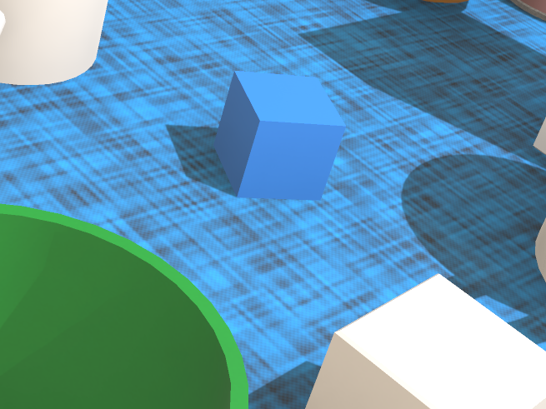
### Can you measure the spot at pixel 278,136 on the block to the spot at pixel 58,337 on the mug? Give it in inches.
approximately 6 in

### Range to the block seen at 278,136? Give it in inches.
approximately 14.7 in

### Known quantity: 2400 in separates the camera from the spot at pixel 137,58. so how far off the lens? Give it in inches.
2400 in can't be right. It looks like about 17.3 in.

